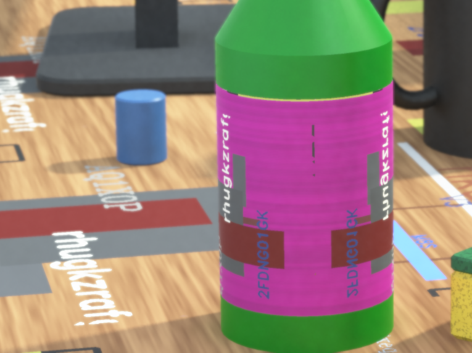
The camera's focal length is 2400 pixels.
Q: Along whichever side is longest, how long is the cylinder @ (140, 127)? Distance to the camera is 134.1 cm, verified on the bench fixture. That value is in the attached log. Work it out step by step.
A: Distance from the camera = 134.1 cm (your figure)
Edge pixels: (139, 90), (142, 165)
Size in pixels = sqrt((142 - 139)**2 + (165 - 90)**2) = 75 px
Real size = distance from the camera * size in pixels / focal length = 134.1 * 75 / 2400 = 4.2 cm
